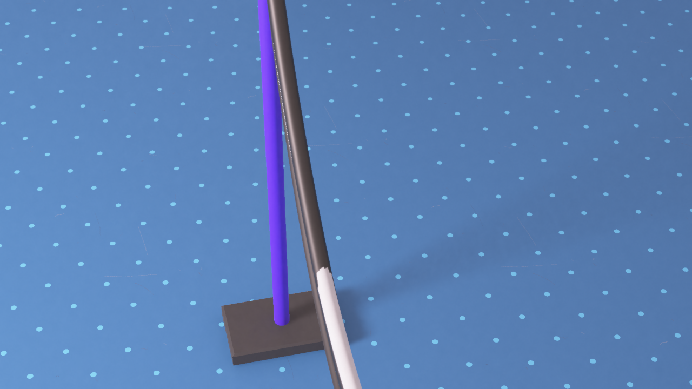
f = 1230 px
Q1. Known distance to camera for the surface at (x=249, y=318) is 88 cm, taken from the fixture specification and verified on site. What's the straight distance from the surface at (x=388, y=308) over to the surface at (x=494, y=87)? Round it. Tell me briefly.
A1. I get 29 cm.

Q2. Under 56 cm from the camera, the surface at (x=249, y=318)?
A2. no

